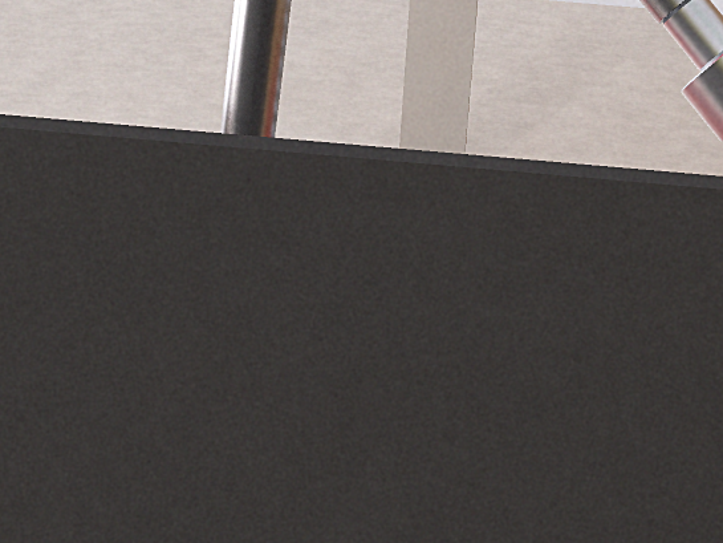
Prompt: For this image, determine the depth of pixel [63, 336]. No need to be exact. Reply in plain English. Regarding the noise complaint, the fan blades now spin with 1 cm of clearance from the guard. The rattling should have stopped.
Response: 108 cm.

